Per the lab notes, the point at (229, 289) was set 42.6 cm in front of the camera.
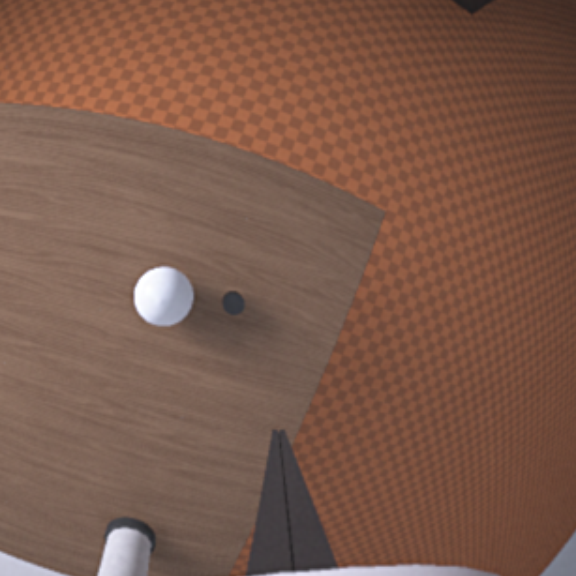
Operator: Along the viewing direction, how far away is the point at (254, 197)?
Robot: approximately 42 cm
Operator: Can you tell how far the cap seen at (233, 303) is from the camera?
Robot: approximately 40 cm
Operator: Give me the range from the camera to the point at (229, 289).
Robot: 42.6 cm
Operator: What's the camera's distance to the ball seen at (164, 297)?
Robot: approximately 34.6 cm
